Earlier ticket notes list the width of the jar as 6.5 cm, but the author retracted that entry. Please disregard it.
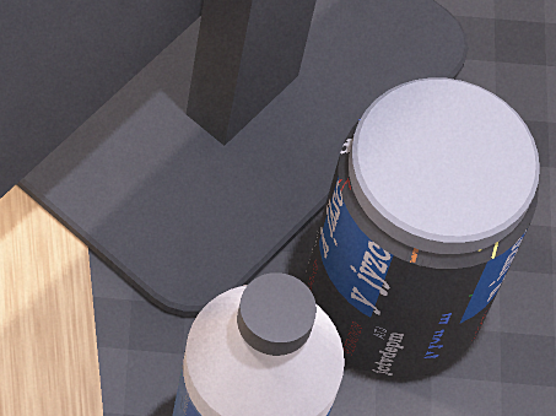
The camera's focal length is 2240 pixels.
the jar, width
~8.1 cm.
